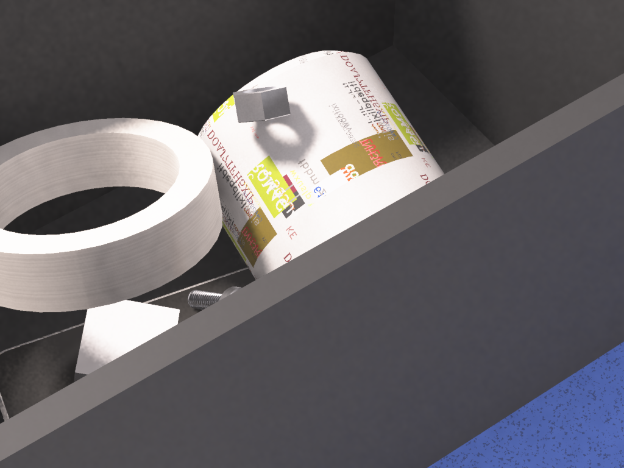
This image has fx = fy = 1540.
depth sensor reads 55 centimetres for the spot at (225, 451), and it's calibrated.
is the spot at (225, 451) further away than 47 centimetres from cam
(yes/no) yes
